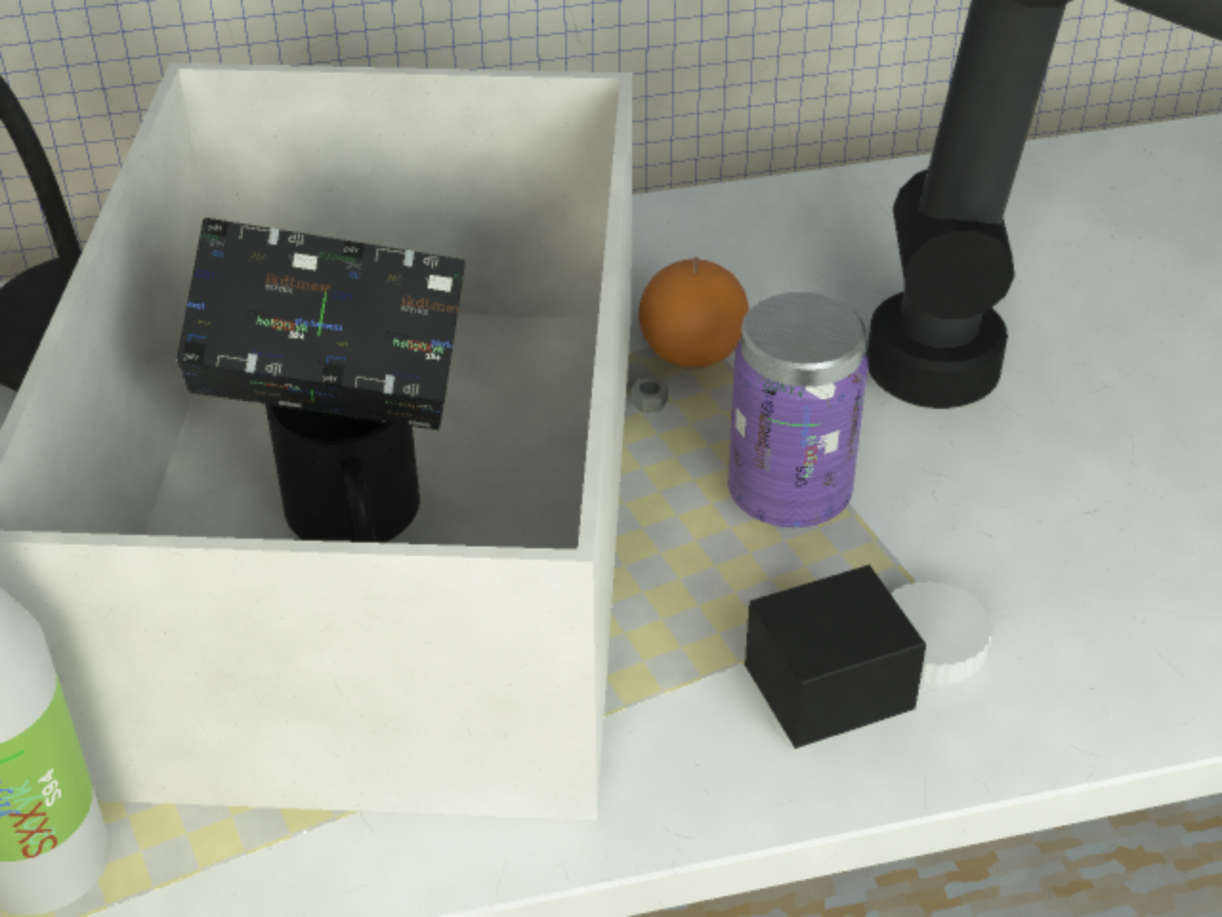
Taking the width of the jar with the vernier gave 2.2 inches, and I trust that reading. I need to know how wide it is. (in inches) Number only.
2.2
